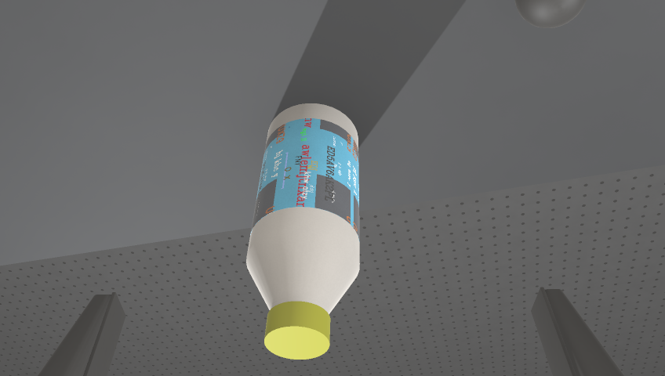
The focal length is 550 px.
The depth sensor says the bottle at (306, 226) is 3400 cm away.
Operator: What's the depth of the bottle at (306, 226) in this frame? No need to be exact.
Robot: 3400 cm can't be right. It looks like about 26 cm.
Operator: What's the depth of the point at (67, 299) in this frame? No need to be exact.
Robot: 194 cm
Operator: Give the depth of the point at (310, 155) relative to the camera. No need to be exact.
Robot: 30 cm
